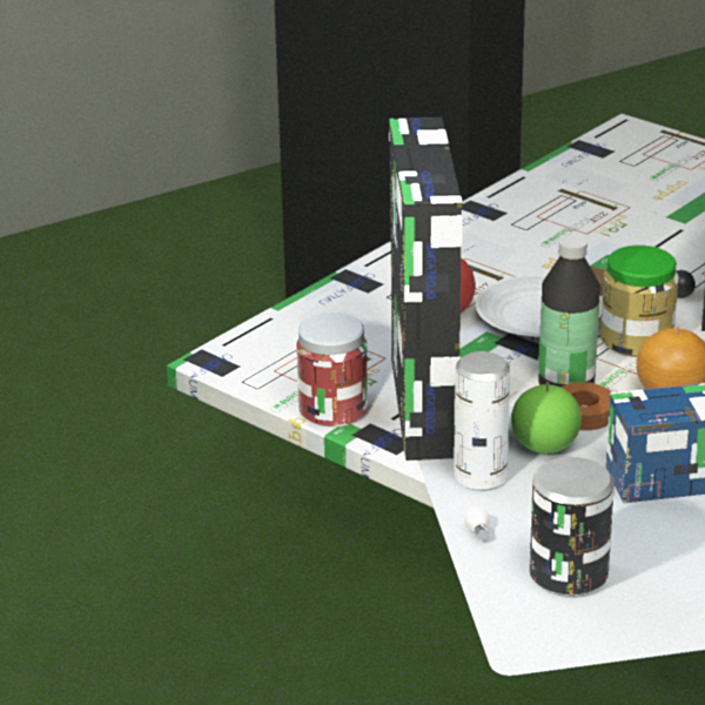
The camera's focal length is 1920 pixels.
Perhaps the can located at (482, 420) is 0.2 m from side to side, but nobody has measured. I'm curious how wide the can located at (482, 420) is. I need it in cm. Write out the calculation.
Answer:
Distance from the camera ≈ 187.1 cm
Opposite edges: (454, 420), (507, 421)
Size in the image = √((507 - 454)² + (421 - 420)²) = 53 px
True size = distance from the camera · size in the image / focal length = 187.1 · 53 / 1920 = 5.2 cm
